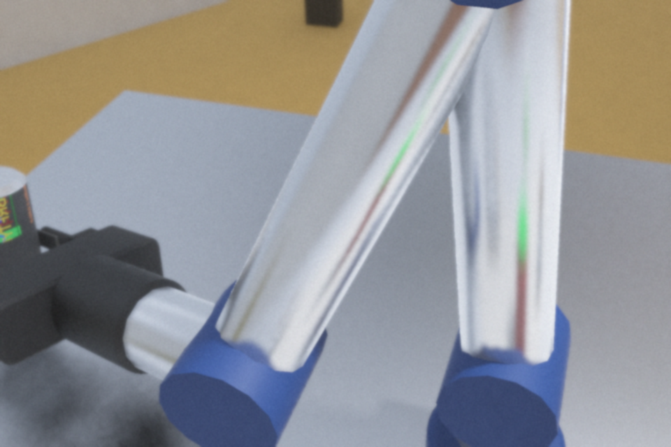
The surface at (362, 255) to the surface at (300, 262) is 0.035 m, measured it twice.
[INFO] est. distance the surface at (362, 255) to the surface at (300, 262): 0.035 m
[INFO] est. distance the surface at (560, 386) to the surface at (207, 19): 3.854 m
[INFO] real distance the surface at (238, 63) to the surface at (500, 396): 3.288 m
